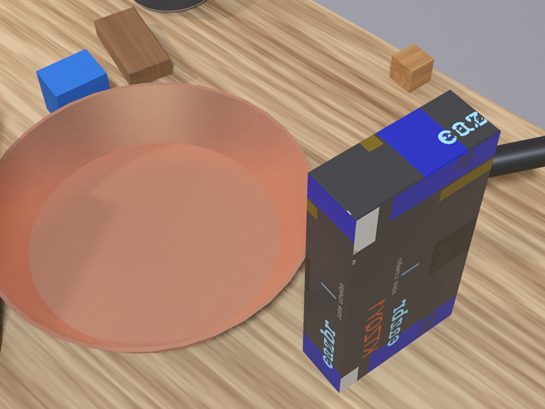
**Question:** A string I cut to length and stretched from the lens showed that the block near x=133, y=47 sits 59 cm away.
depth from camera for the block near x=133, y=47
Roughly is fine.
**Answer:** 59 cm

